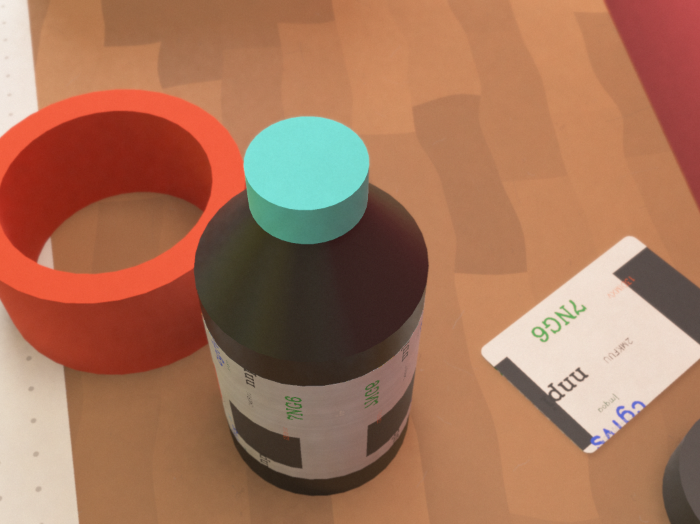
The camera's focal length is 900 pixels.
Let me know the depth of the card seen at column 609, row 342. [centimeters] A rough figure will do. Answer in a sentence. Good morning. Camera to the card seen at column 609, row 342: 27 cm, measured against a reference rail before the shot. No need to estimate: it's 27 cm.
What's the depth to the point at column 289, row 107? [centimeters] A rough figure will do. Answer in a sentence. That's 33 cm.
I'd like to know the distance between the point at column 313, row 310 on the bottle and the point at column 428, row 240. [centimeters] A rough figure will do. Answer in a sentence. It comes to 12 cm.
